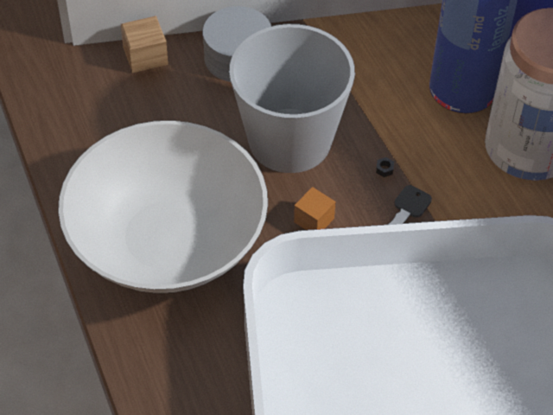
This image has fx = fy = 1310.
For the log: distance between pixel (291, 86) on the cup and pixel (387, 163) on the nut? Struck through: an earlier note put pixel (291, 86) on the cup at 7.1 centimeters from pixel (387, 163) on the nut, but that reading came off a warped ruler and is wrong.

9.5 centimeters

